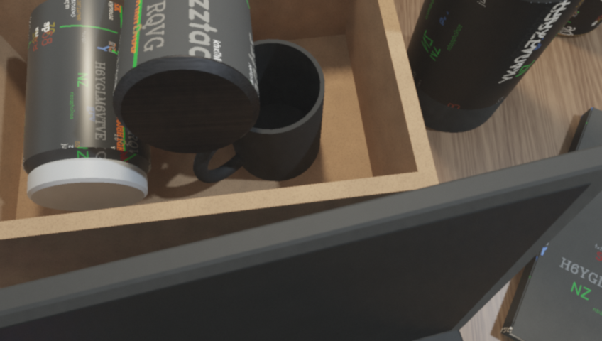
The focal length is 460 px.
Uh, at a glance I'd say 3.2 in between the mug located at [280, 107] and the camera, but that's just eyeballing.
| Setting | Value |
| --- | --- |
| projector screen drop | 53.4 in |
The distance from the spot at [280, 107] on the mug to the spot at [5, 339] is 11 in.
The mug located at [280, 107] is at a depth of 15.2 in.
